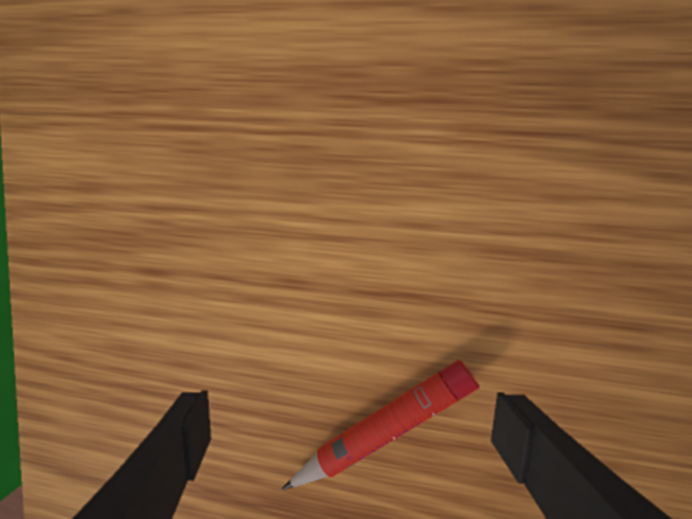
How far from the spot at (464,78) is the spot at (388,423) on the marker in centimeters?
Roughly 20 centimeters.

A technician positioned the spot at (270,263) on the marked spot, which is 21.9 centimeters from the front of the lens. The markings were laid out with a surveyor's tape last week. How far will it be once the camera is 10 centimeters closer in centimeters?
11.9 centimeters.

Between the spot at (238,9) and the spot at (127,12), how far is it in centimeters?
Roughly 7.2 centimeters.

